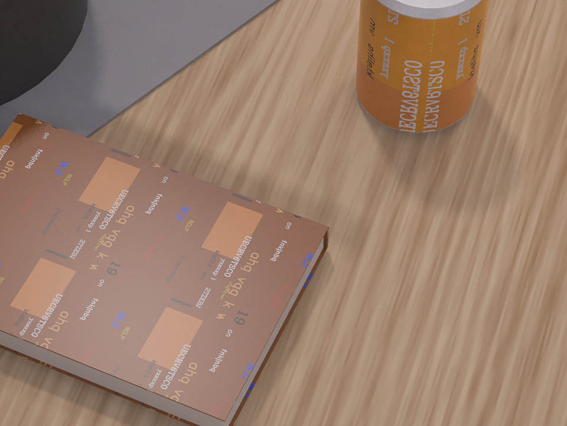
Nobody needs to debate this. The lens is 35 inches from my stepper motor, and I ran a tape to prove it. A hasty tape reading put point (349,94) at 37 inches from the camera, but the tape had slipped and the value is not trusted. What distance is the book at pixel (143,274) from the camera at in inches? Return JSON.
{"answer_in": 37}
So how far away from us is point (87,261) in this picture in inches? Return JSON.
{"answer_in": 37.2}
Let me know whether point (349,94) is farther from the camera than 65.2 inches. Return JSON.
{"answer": false}
